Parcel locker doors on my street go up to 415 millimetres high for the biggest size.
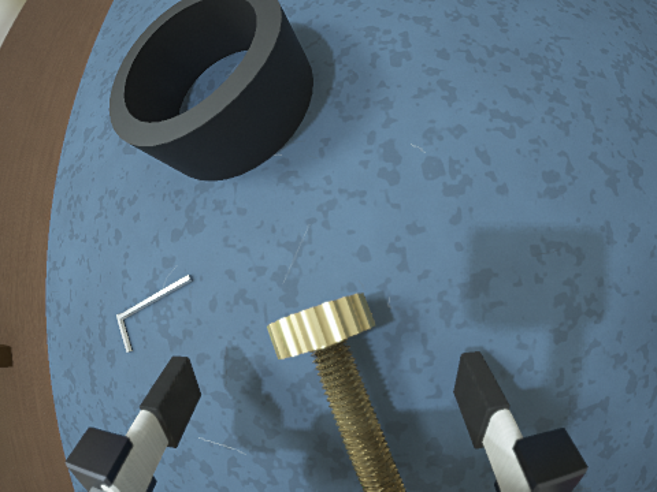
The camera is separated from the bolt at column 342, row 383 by 113 millimetres.
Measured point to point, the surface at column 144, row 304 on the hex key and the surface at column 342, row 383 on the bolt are 119 millimetres apart.
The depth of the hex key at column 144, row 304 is 165 millimetres.
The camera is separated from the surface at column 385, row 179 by 146 millimetres.
